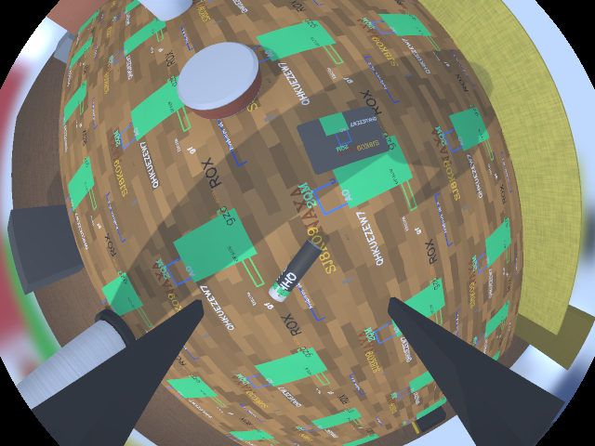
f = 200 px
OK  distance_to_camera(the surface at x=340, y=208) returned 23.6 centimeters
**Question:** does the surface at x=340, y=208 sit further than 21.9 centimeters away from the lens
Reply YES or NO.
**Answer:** YES.

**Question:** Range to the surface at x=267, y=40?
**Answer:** 20.5 centimeters.

